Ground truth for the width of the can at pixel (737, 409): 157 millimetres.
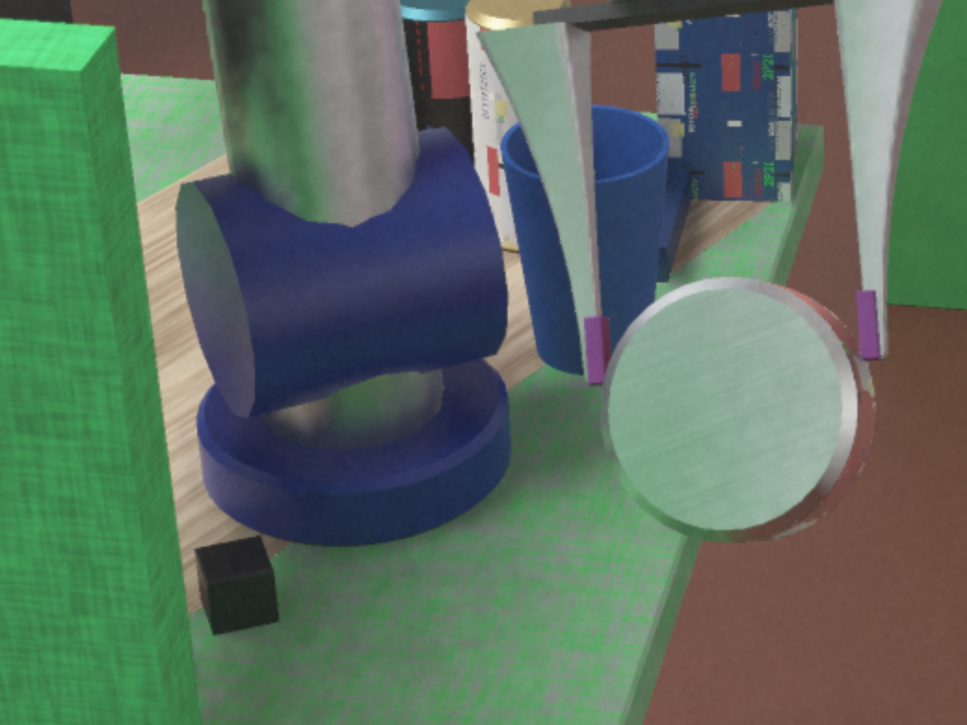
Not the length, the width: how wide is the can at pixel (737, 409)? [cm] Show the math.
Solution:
Physical size ≈ 15.7 cm (your figure)
Answer: 15.7 cm
